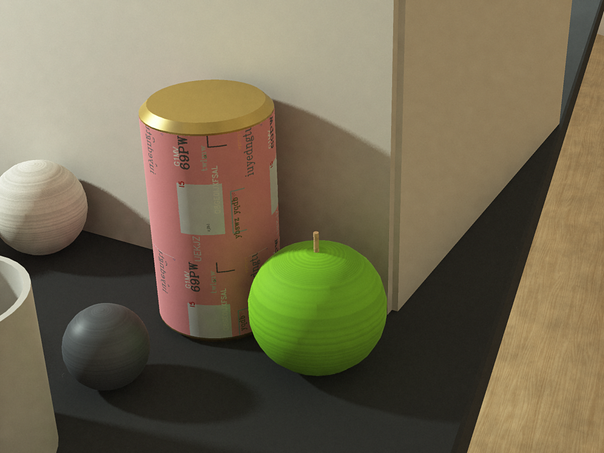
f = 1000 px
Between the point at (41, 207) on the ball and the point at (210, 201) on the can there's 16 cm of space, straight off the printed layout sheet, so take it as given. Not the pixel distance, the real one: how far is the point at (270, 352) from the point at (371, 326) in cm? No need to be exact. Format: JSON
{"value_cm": 6}

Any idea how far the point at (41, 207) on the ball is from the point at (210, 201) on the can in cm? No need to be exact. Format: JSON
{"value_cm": 16}

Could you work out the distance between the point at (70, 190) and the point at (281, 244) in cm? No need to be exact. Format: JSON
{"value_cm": 15}

